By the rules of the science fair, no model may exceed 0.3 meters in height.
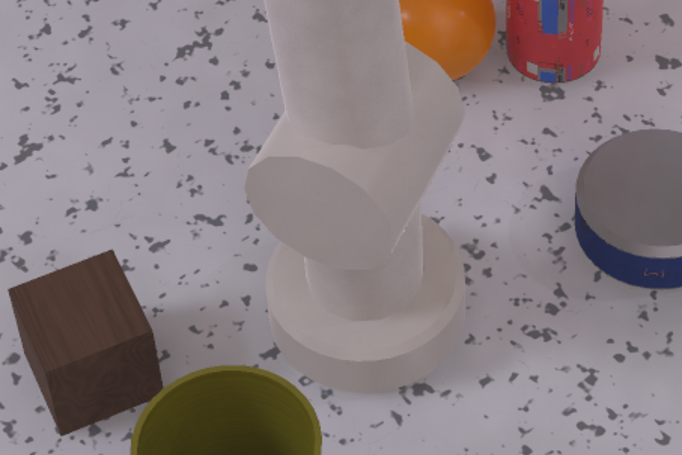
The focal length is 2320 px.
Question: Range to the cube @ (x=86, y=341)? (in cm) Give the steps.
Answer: Actual size ≈ 6.1 cm
Endpoints: (30, 364), (146, 317)
Size in pixels = sqrt((146 - 30)^2 + (364 - 317)^2) = 125 px
Distance from the camera = focal length * actual size / size in pixels = 2320 * 6.1 / 125 = 113.2 cm
